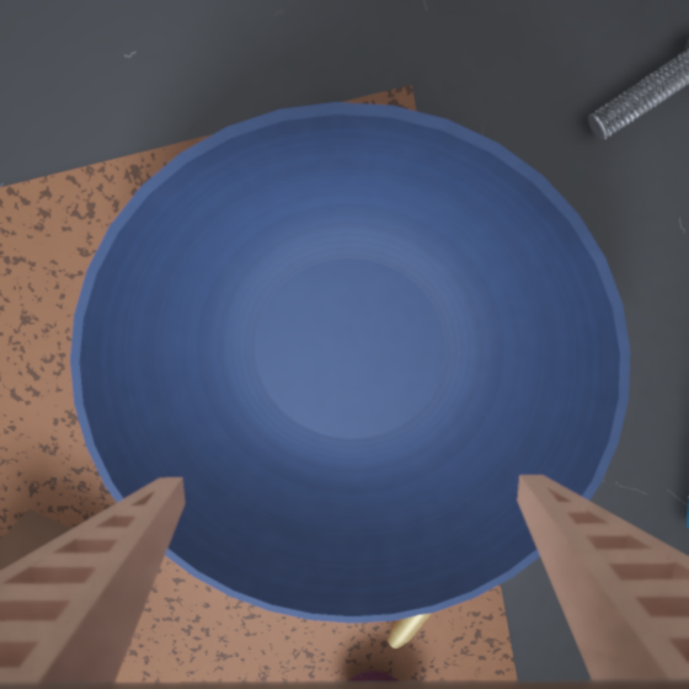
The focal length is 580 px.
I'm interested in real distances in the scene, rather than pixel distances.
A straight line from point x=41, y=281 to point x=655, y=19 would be 24 centimeters long.
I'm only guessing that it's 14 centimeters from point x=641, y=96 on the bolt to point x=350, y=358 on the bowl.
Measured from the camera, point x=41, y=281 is 23 centimeters away.
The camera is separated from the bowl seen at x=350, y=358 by 23 centimeters.
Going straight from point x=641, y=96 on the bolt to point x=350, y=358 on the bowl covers 13 centimeters.
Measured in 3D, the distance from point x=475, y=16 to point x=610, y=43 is 5 centimeters.
